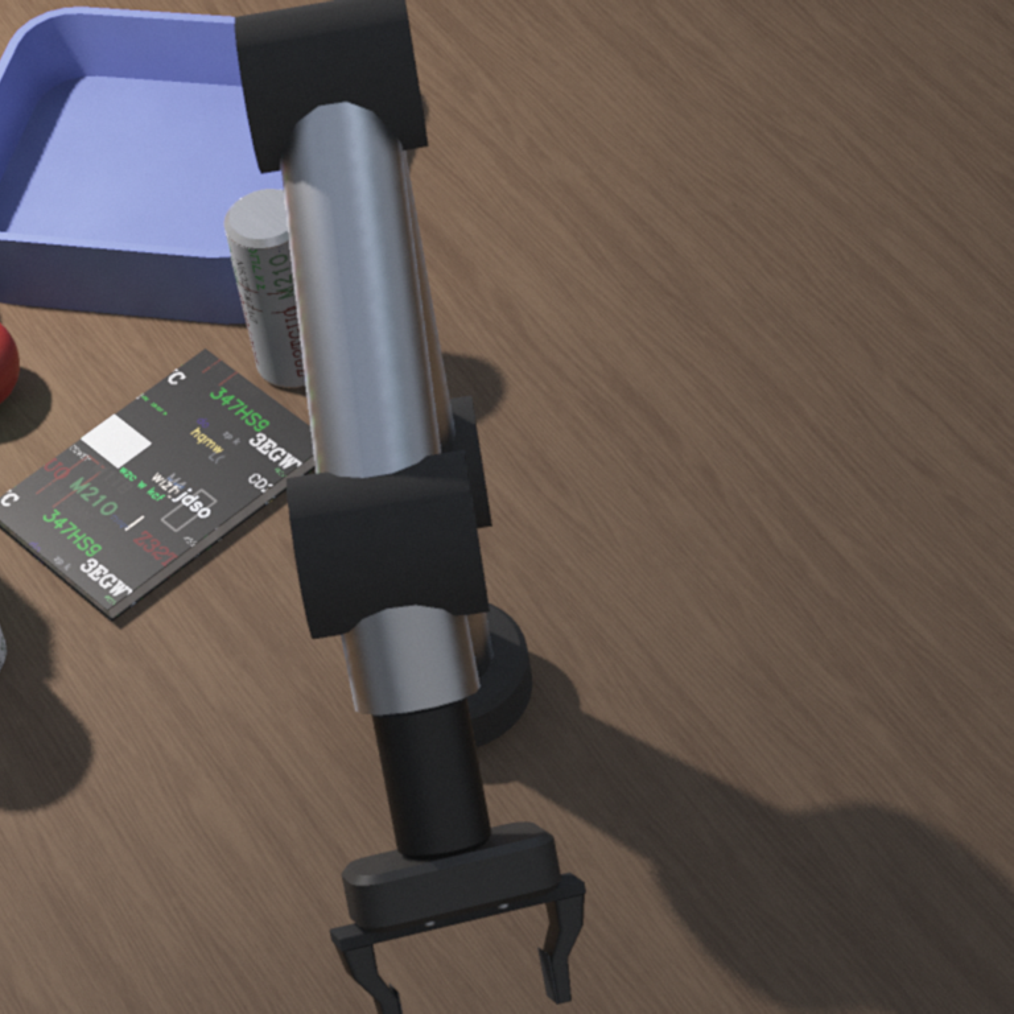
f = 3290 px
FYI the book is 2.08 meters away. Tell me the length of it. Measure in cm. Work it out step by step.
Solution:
Distance = 208.0 cm (your figure)
Edge pixels: (45, 567), (271, 397)
Size in the image = √((271 - 45)² + (567 - 397)²) = 283 px
Real size = distance · size in the image / focal length = 208.0 · 283 / 3290 = 17.9 cm
